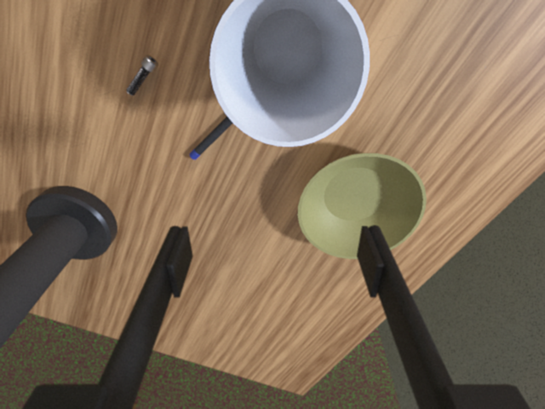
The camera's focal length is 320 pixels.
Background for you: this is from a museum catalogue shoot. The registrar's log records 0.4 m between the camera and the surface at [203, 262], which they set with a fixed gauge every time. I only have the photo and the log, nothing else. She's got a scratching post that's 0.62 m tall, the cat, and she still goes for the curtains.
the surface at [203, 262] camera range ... 0.4 m
